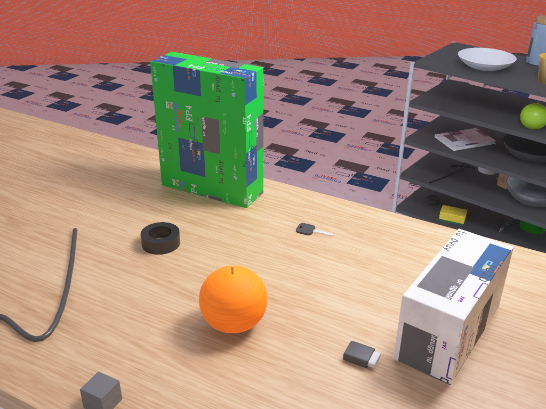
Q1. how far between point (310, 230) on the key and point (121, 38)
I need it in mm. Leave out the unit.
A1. 3632

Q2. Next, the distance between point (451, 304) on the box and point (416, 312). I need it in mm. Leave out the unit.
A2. 37

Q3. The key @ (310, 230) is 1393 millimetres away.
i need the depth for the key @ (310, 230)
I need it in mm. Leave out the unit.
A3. 1393

